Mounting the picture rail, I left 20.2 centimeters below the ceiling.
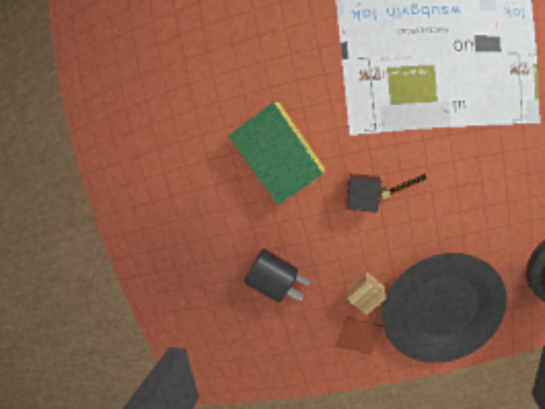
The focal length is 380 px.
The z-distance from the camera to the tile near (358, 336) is 43.8 centimeters.
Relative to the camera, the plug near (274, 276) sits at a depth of 39.8 centimeters.
